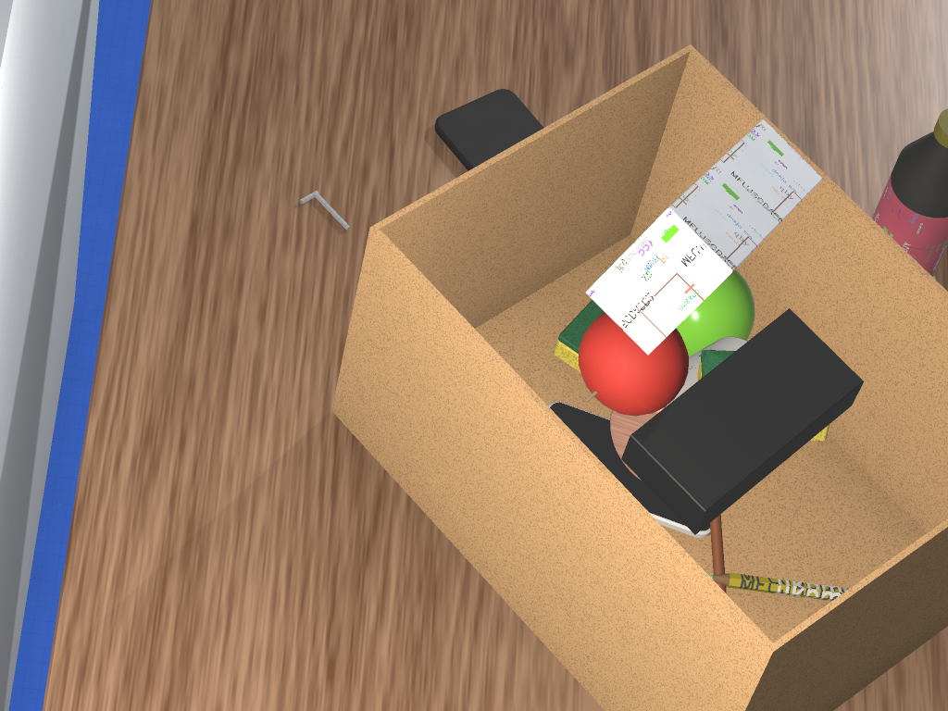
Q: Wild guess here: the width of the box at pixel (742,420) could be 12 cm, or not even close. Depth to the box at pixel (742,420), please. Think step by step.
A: True span ≈ 7.7 cm
Endpoints: (705, 375), (779, 464)
Span in the image = √((779 - 705)² + (464 - 375)²) = 116 px
Focal length ≈ 3000 px
Depth = focal length × true span / span in the image = 3000 × 7.7 / 116 = 199.1 cm
